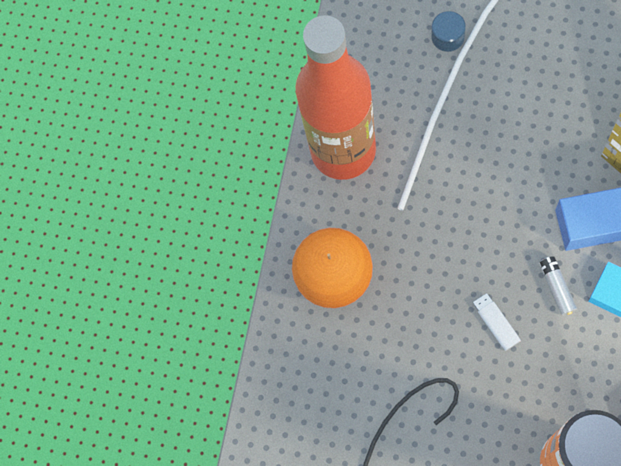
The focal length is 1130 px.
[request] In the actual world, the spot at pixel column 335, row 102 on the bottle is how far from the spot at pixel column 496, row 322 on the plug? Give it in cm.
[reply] 24 centimeters.
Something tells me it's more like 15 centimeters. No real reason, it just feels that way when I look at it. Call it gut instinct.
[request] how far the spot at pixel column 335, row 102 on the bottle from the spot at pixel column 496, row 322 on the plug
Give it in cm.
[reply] 24 centimeters.
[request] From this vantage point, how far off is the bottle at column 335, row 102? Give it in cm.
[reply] 87 centimeters.
